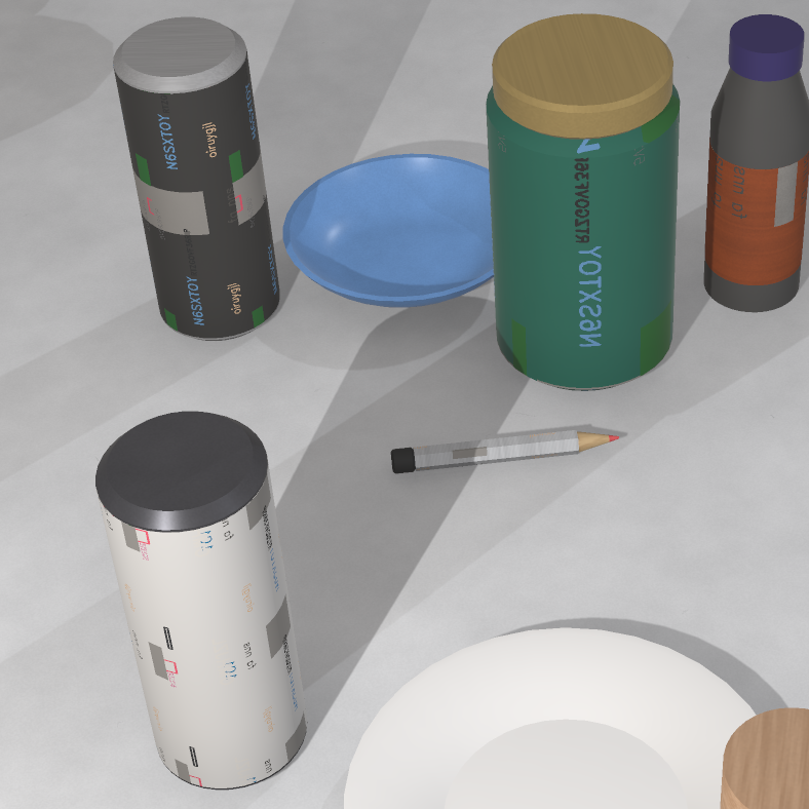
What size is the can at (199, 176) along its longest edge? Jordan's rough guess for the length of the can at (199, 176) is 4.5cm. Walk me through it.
Depth: about 83.5 cm
Endpoints: (172, 17), (233, 338)
Size in pixels = sqrt((233 - 172)^2 + (338 - 17)^2) = 327 px
Focal length: about 2010 px
Real size = depth * size in pixels / focal length = 83.5 * 327 / 2010 = 13.6 cm
